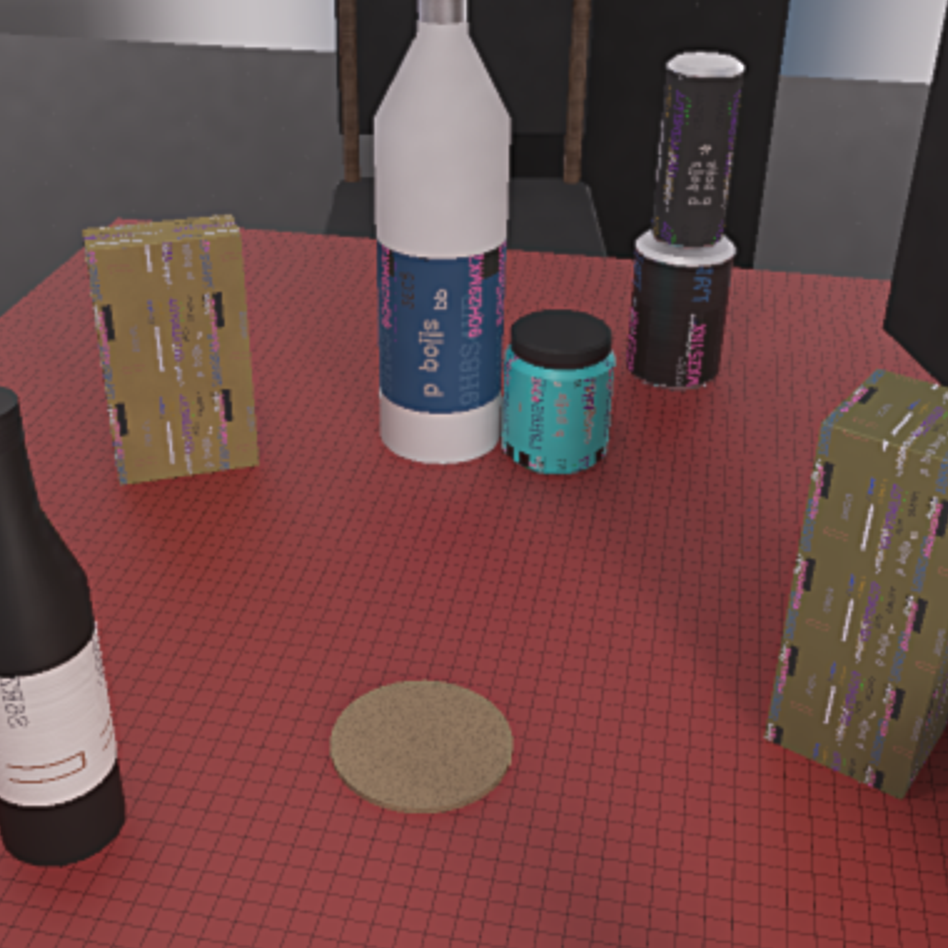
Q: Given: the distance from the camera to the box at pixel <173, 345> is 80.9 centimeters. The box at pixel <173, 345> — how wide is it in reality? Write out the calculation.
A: Distance ≈ 80.9 cm (from the question)
Endpoints: (100, 357), (248, 336)
Span in pixels = √((248 - 100)² + (357 - 336)²) = 149 px
Focal length ≈ 1300 px
Physical span = distance × span in pixels / focal length = 80.9 × 149 / 1300 = 9.3 cm
